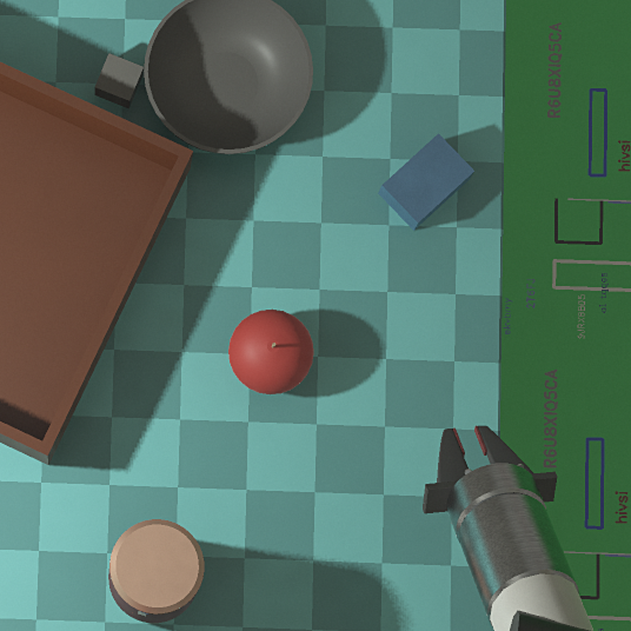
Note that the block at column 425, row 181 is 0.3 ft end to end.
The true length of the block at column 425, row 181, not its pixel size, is 0.3 ft.
